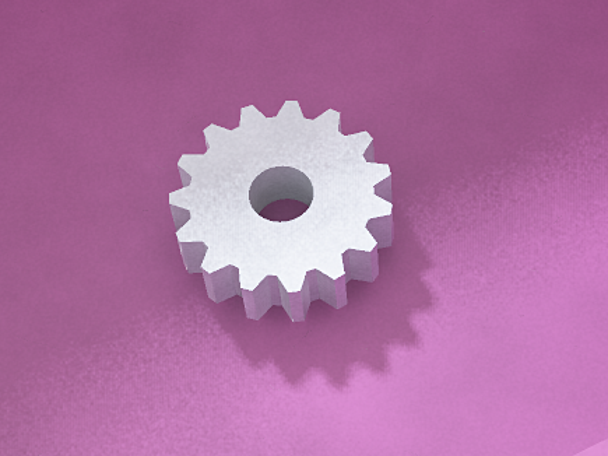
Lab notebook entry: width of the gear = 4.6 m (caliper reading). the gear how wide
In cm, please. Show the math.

4.6 m can't be right, so I'll go by the picture.
Distance ≈ 35.1 cm
Endpoints: (173, 216), (392, 206)
Size in the image = √((392 − 173)² + (216 − 206)²) = 219 px
Focal length ≈ 1670 px
Physical size = distance × size in the image ÷ focal length = 35.1 × 219 ÷ 1670 = 4.6 cm
